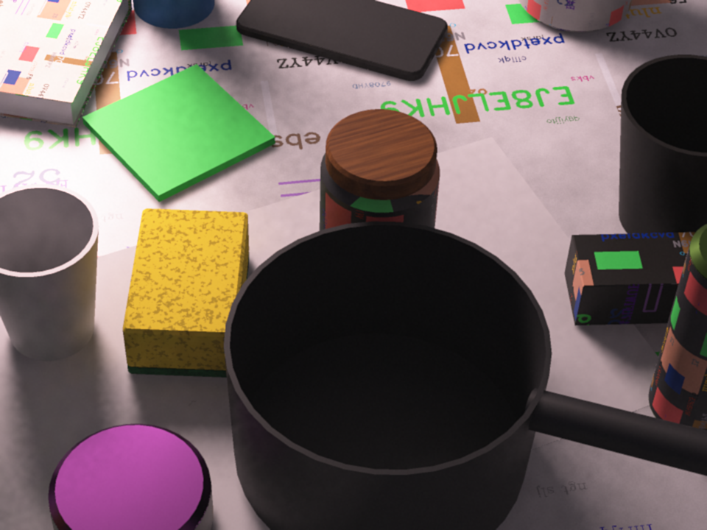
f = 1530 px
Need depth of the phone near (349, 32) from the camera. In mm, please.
The depth of the phone near (349, 32) is 1098 millimeters.
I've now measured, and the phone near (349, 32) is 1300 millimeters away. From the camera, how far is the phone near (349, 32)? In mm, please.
Measured from the camera, the phone near (349, 32) is 1300 millimeters away.
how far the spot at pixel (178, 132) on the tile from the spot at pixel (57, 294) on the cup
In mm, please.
A string stretched from the spot at pixel (178, 132) on the tile to the spot at pixel (57, 294) on the cup would measure 251 millimeters.
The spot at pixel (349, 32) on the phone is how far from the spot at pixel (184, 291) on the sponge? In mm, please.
Between the spot at pixel (184, 291) on the sponge and the spot at pixel (349, 32) on the phone, the distance is 350 millimeters.
